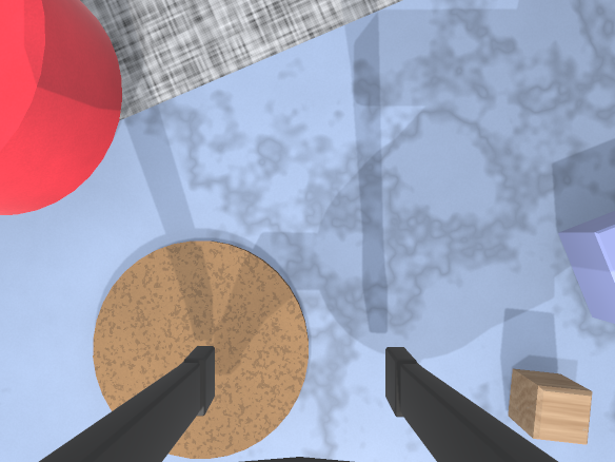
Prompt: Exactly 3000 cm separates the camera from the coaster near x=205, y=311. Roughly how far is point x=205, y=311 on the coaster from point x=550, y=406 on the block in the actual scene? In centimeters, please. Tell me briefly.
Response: About 14.1 cm apart.

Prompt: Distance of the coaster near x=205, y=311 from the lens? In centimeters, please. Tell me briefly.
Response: Roughly 15.8 cm. The 3000 cm figure must have the wrong number or unit.

